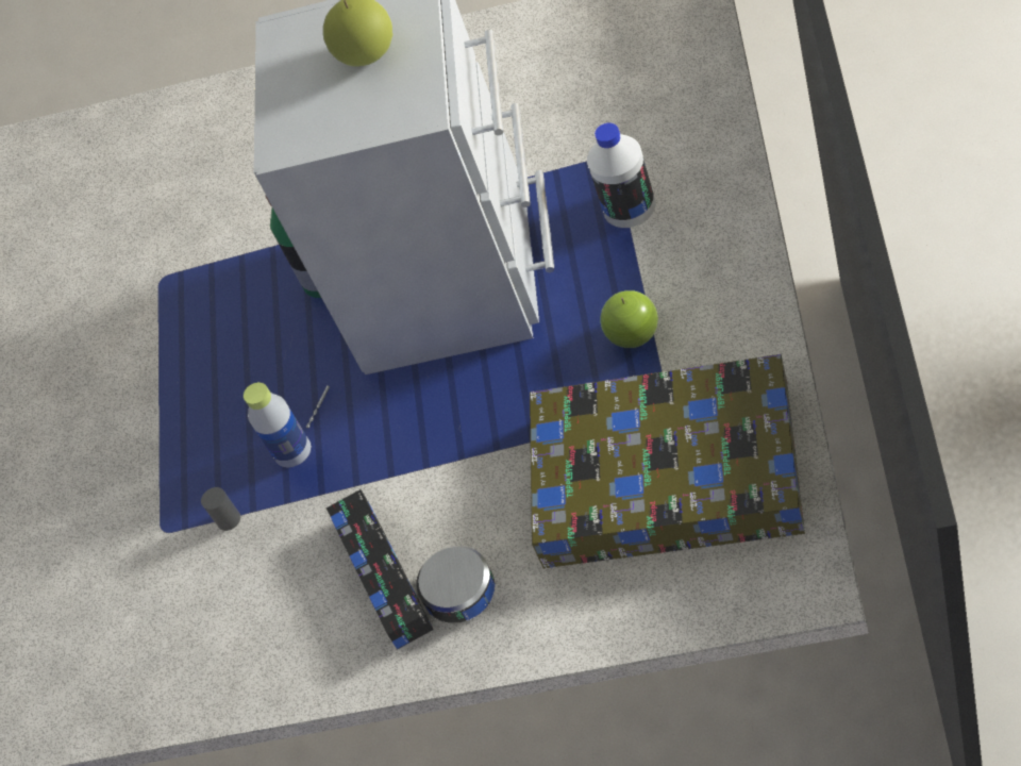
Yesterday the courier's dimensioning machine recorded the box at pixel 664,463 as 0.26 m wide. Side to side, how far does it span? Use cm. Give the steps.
Physical size: about 26.0 cm (given)
So the width is 26.0 cm.
